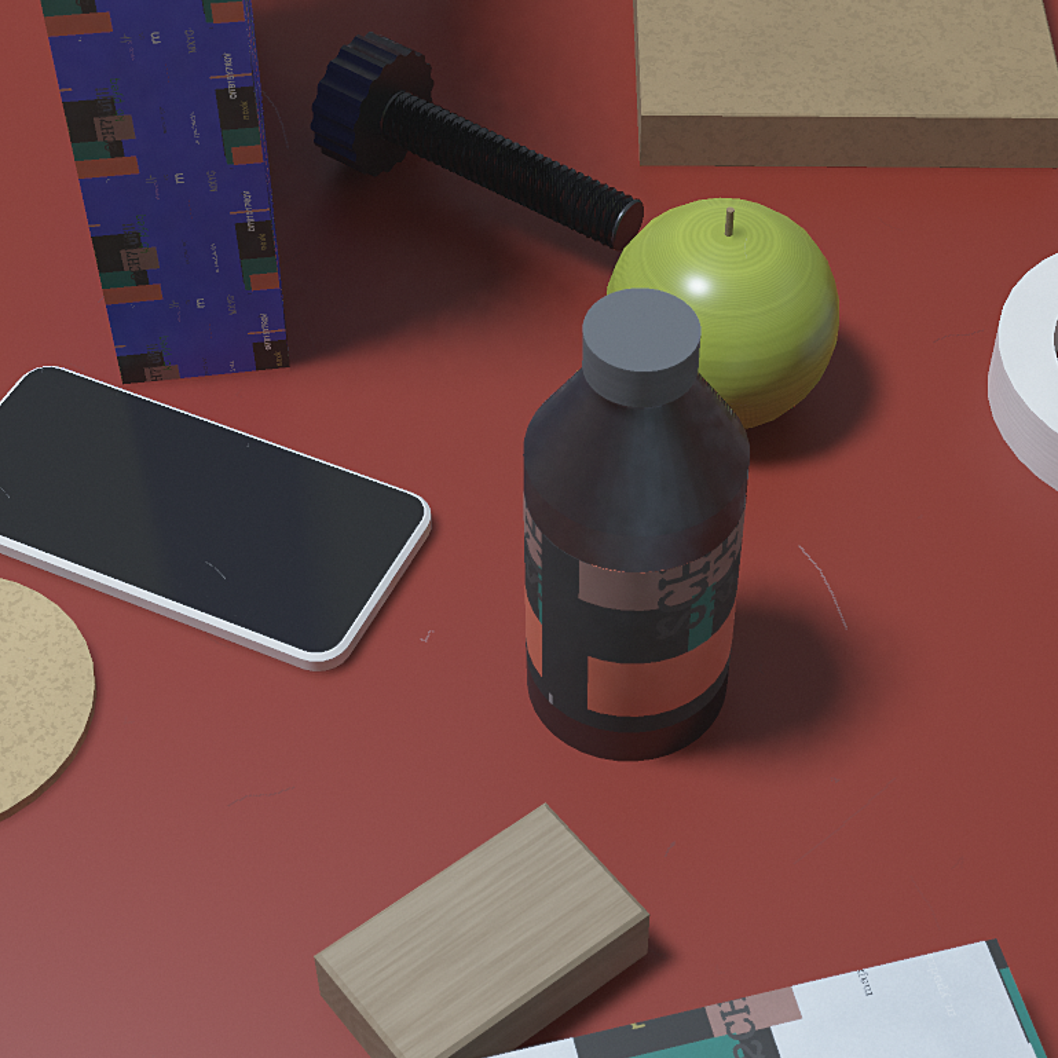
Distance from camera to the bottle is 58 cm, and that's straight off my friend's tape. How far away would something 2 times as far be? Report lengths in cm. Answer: 116 cm
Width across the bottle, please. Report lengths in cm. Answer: 6 cm
